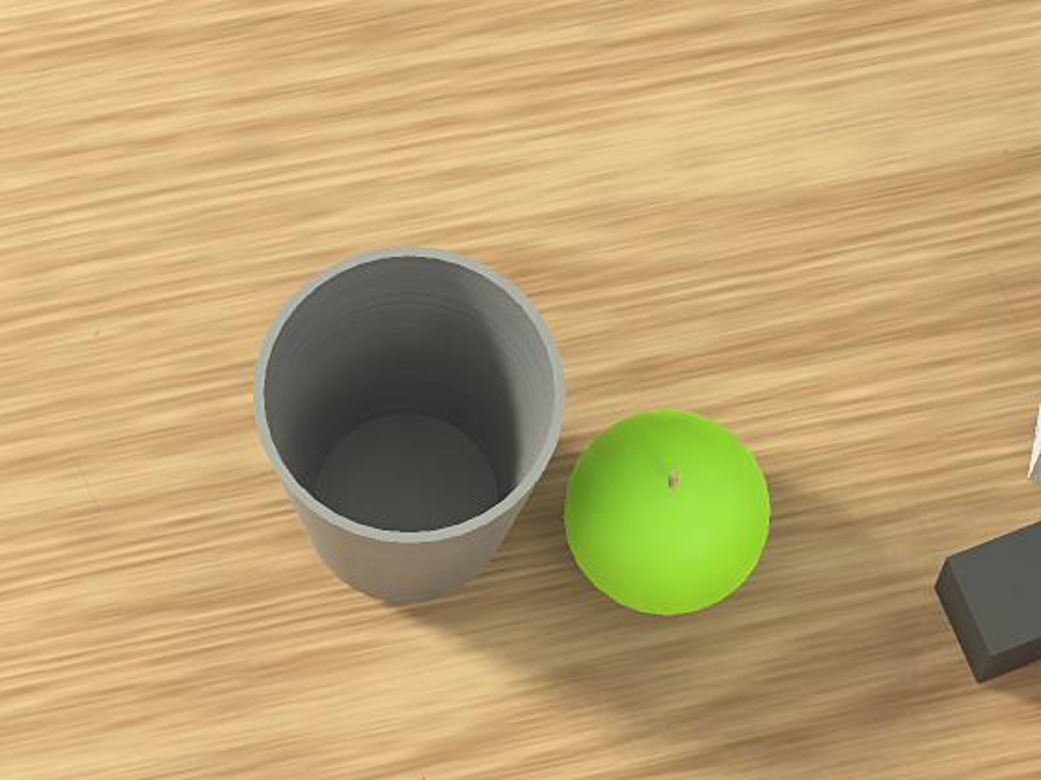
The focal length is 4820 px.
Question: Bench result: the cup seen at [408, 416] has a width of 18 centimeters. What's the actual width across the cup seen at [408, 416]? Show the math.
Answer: True span = 18.0 cm (given)
No estimate is needed, so the answer is 18.0 cm.
